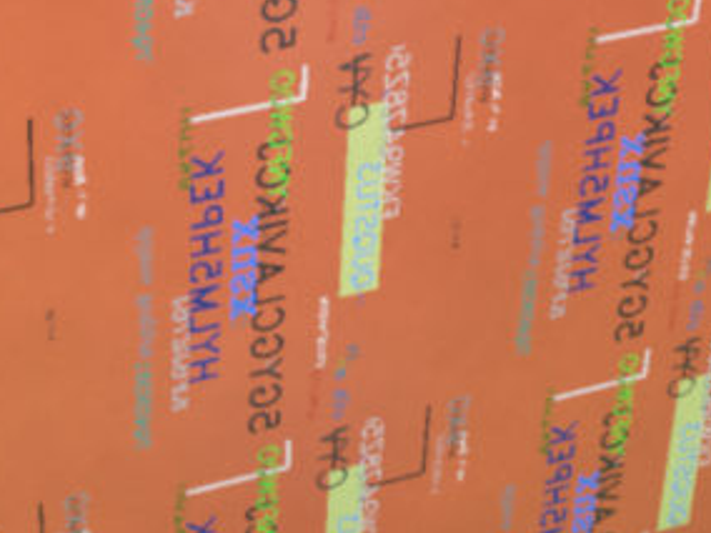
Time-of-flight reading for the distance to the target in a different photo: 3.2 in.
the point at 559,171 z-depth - 24.8 in
